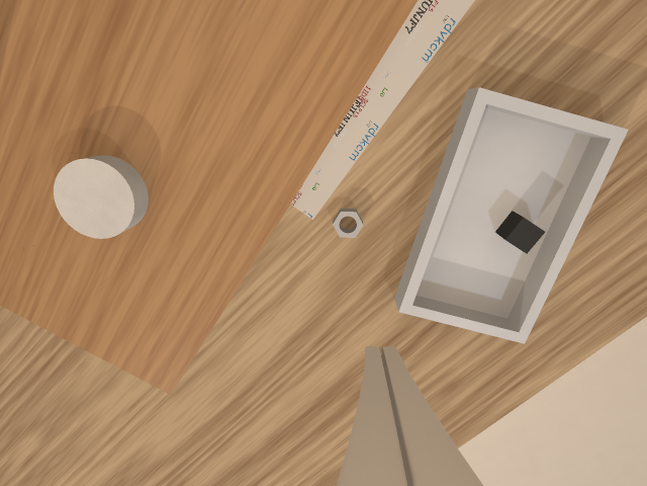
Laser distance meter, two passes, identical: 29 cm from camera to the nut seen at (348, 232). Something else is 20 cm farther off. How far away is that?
49 cm
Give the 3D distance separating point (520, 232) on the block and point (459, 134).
7.9 cm
